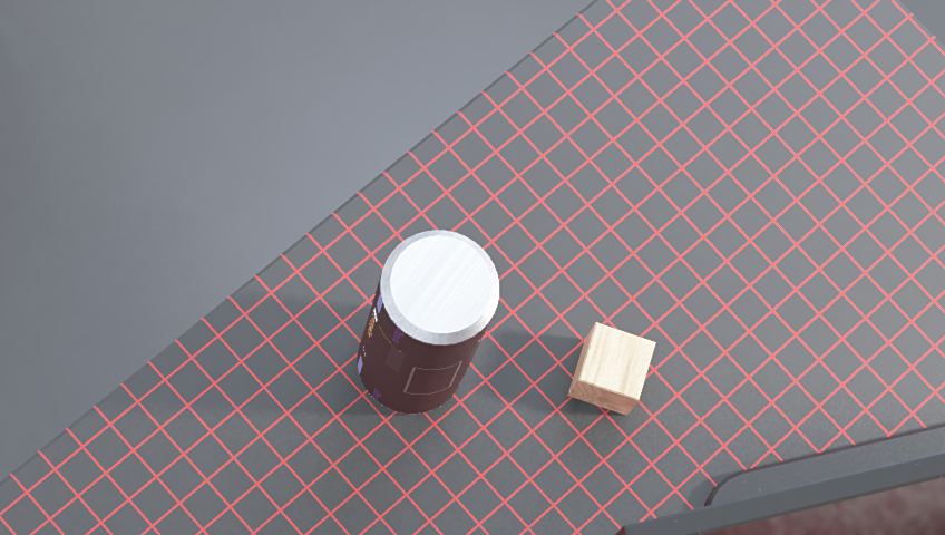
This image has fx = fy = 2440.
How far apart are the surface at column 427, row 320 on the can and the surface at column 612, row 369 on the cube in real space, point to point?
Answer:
I'd say 145 millimetres.
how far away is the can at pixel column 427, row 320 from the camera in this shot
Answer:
Roughly 1071 millimetres from the viewpoint.
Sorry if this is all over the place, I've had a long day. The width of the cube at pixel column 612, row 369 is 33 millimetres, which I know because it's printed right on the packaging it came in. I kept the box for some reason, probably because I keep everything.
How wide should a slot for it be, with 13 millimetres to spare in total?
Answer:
That would be 46 millimetres.
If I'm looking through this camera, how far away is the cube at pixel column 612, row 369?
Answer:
Depth: 1184 millimetres.
